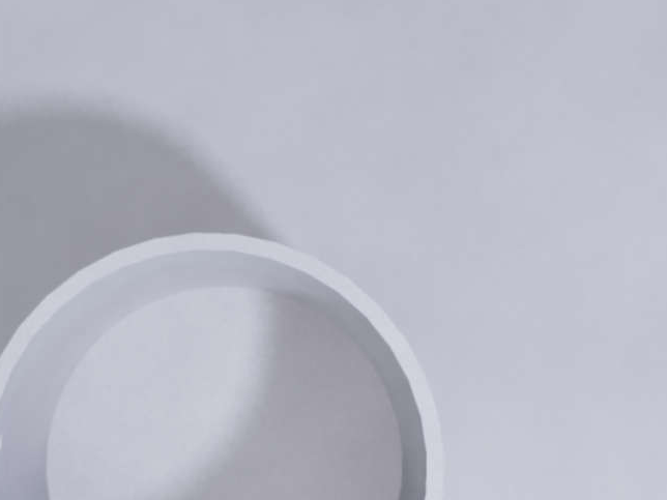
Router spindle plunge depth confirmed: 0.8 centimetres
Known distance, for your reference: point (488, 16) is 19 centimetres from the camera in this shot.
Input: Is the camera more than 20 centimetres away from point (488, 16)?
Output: No
